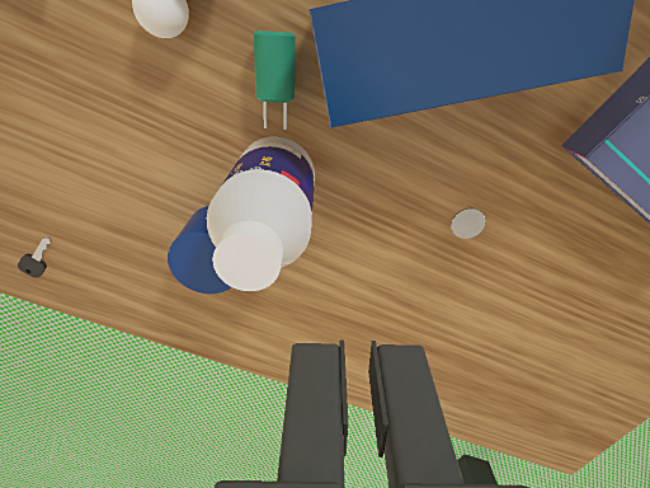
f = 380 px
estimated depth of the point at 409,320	13.4 inches
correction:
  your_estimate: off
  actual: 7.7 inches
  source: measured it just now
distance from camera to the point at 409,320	7.7 inches
